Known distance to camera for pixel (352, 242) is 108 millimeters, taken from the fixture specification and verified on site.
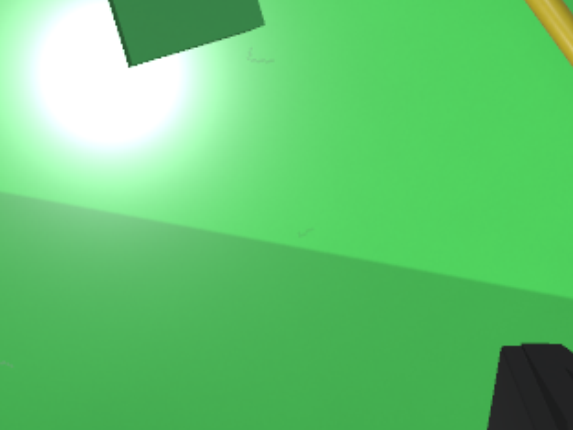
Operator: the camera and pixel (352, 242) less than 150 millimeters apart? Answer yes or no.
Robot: yes
